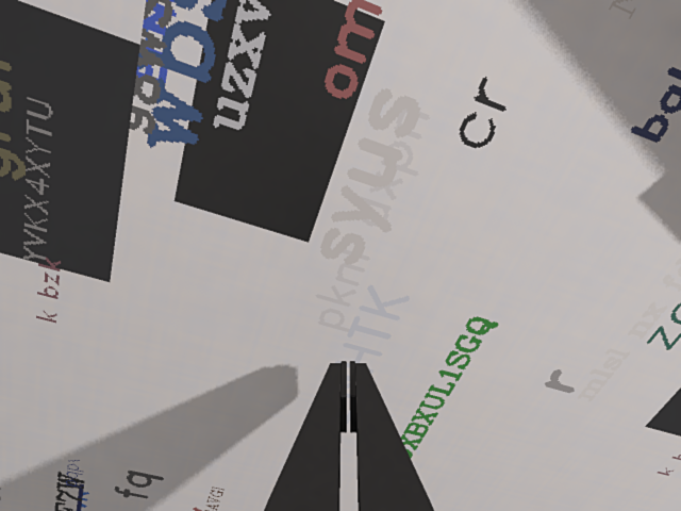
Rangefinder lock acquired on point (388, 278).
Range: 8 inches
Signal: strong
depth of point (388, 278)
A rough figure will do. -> 8 inches
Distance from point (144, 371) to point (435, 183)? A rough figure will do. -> about 7 inches
